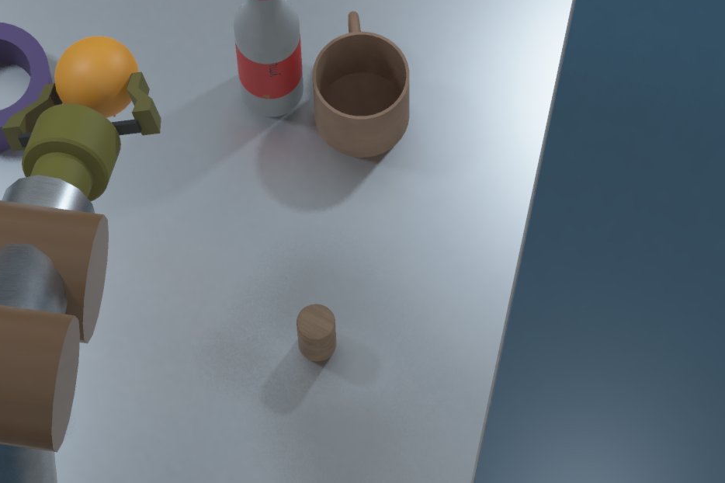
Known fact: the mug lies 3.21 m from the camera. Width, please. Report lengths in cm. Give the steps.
Distance ~ 321.0 cm (as stated)
Opposite edges: (313, 84), (409, 84)
Size in the image = 409 - 313 = 96 px
Focal length ~ 3450 px
Physical size = distance * size in the image / focal length = 321.0 * 96 / 3450 = 8.9 cm
